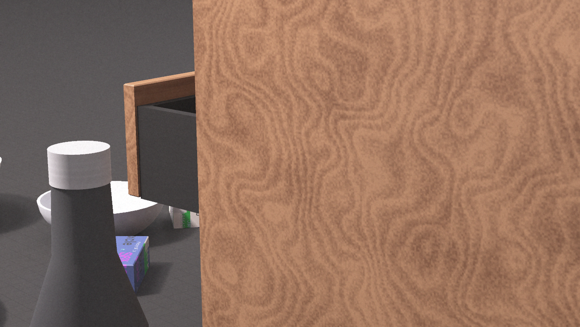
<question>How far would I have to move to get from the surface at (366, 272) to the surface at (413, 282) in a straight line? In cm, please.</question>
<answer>approx. 3.7 cm</answer>
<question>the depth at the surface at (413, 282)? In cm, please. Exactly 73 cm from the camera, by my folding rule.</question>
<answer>73 cm</answer>
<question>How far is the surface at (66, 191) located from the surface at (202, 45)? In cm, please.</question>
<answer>approx. 26.4 cm</answer>
